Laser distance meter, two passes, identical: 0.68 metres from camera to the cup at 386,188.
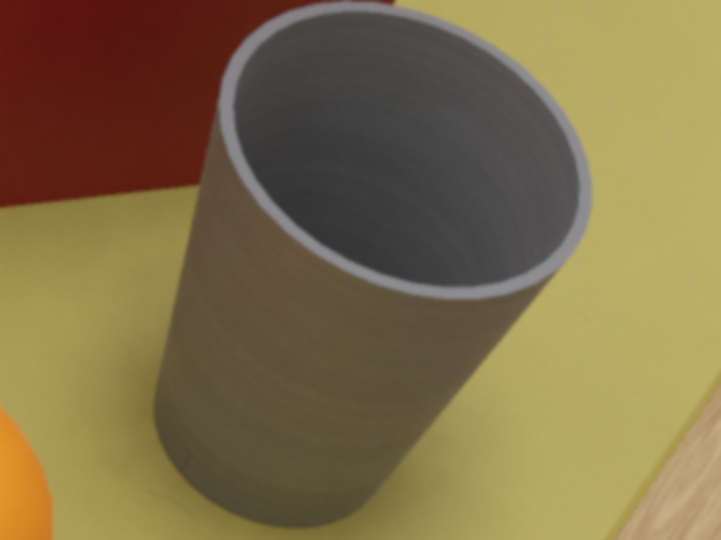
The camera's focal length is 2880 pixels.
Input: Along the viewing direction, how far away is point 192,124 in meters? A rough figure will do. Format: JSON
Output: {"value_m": 0.72}
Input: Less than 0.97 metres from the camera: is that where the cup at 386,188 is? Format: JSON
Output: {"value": true}
